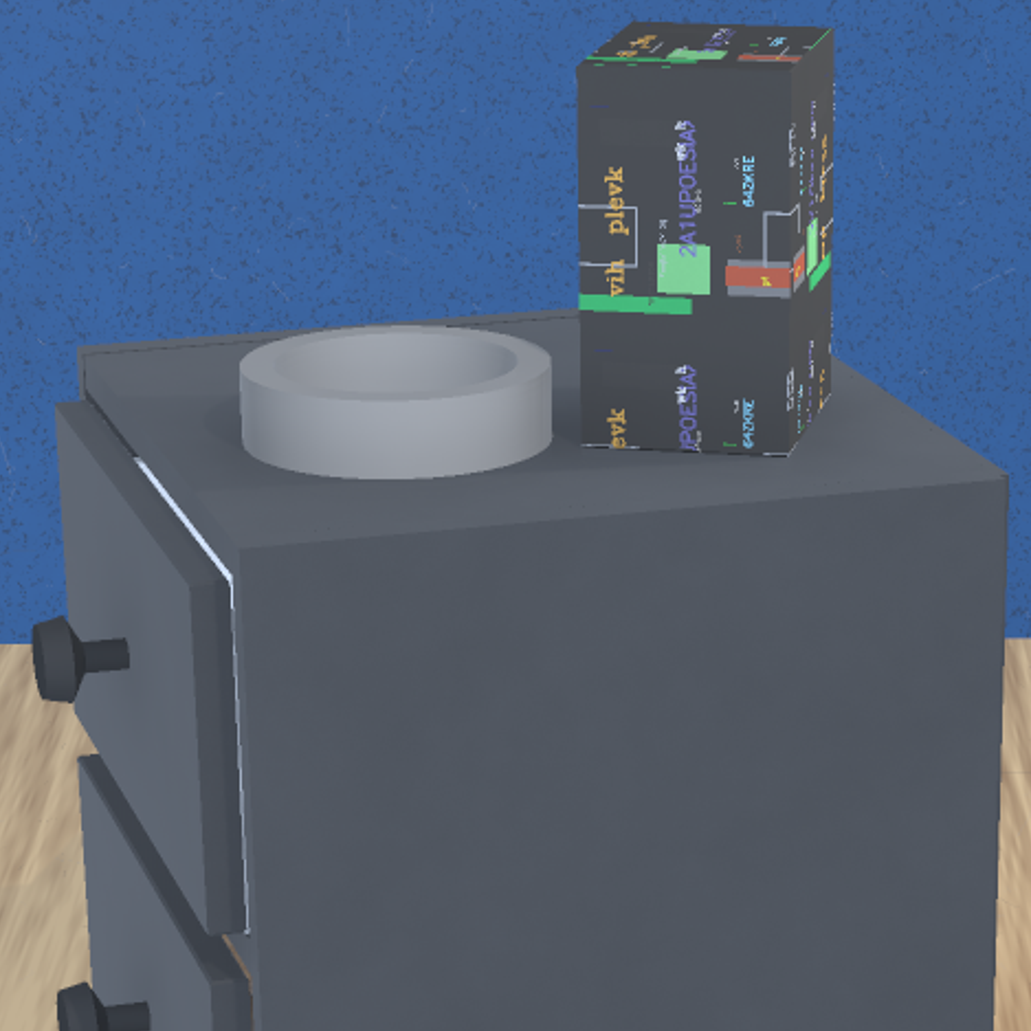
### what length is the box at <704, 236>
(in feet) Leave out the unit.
0.4

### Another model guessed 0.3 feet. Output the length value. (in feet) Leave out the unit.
0.4

